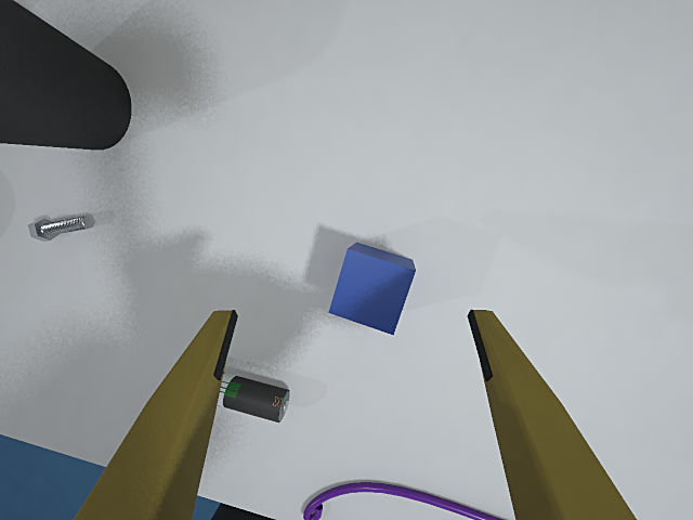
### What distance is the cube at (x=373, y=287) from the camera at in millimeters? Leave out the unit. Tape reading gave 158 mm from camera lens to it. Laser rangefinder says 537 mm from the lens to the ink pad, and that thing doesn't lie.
158

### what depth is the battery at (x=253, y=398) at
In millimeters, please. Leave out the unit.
200

